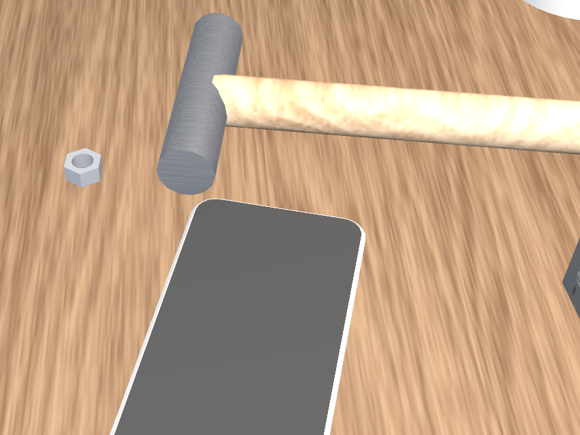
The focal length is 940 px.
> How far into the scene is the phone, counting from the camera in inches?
14
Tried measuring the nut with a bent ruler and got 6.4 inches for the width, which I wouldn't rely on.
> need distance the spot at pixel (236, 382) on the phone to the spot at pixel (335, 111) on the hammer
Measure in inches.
6.1
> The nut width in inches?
0.7
